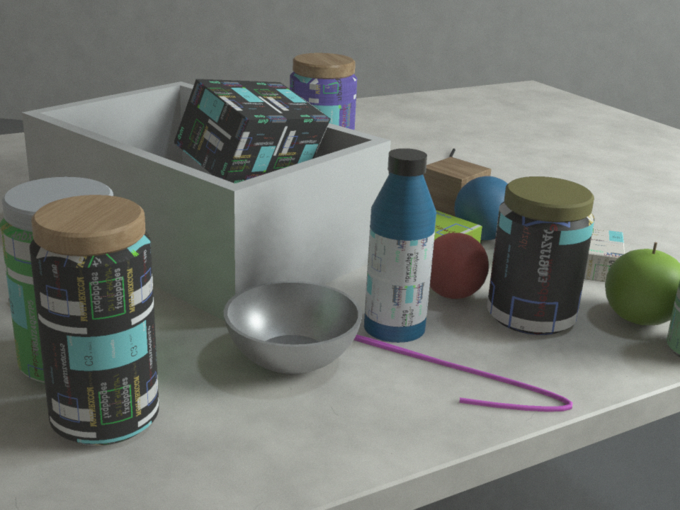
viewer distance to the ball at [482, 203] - 88.2 centimetres
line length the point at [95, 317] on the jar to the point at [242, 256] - 19.5 centimetres
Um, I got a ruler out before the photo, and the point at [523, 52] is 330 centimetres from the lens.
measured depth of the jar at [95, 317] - 54.1 centimetres
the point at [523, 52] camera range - 330 centimetres
